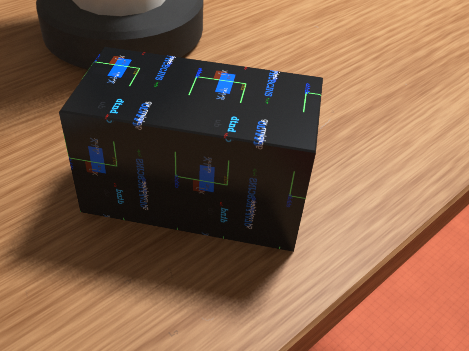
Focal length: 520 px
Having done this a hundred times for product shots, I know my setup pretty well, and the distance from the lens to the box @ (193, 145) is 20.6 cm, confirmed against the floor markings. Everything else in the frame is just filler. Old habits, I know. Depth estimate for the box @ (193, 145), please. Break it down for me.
Depth = 20.6 cm (as stated)
There's nothing to calculate: the depth is 20.6 cm.
